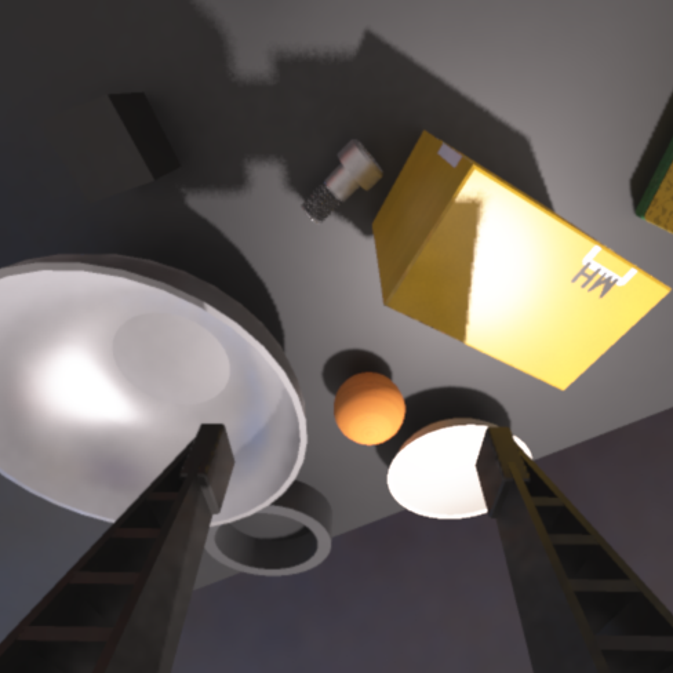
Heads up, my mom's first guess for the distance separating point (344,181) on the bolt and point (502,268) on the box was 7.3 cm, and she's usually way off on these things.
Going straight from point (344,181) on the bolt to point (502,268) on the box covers 8 cm.
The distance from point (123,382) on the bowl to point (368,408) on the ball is 14.6 cm.
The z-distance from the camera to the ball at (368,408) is 20.1 cm.
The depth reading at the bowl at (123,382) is 23.6 cm.
